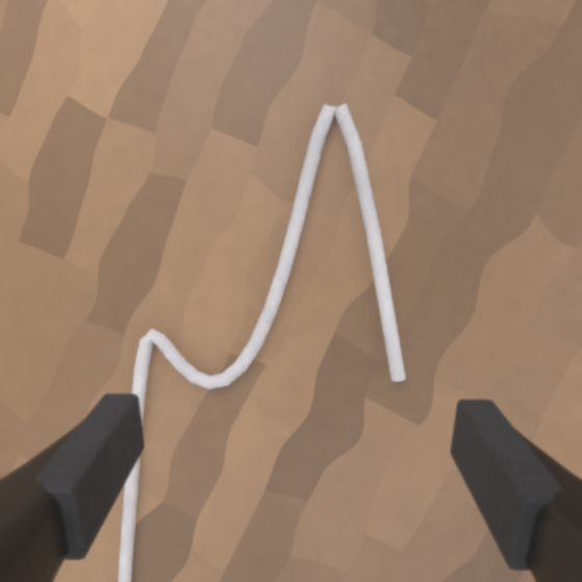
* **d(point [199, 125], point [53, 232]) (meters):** 0.074
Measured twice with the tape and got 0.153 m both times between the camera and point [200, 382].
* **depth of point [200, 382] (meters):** 0.153
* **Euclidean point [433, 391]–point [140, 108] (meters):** 0.149
